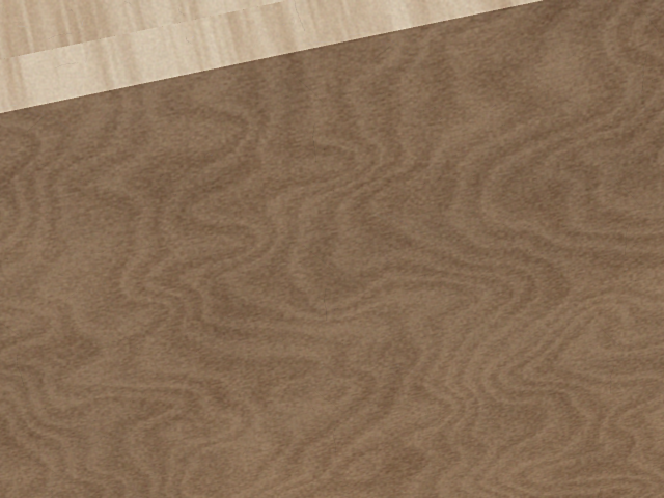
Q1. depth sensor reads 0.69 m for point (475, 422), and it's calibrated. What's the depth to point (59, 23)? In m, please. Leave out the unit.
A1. 0.549

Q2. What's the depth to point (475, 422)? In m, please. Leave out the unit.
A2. 0.69

